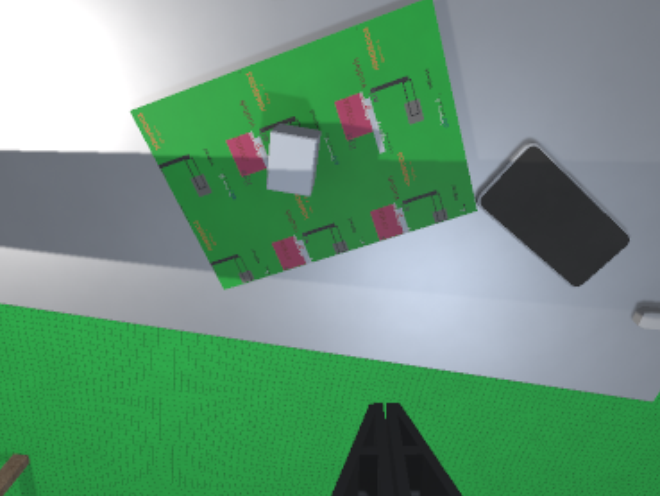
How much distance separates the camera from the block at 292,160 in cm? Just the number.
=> 32.1
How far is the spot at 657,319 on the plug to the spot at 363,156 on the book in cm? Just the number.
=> 32.7
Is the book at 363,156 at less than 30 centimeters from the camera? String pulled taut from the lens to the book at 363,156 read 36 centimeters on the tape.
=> No.
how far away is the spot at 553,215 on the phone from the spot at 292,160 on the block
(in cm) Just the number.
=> 23
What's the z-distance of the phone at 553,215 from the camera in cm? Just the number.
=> 37.2
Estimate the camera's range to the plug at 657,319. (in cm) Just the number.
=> 39.8
